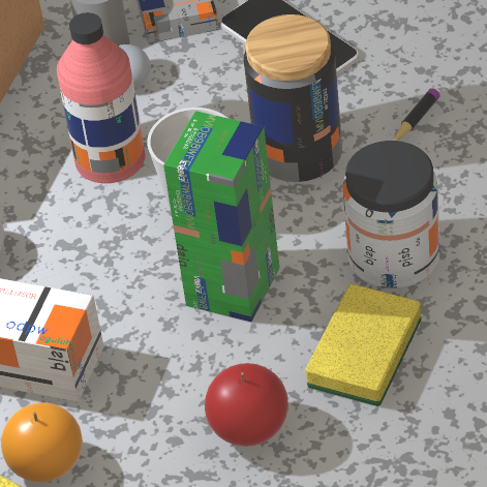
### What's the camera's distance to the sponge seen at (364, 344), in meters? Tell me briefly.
Roughly 2.06 metres from the viewpoint.

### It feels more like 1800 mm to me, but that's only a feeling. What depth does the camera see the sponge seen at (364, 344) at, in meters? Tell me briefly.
The camera is 2.06 metres from the sponge seen at (364, 344).

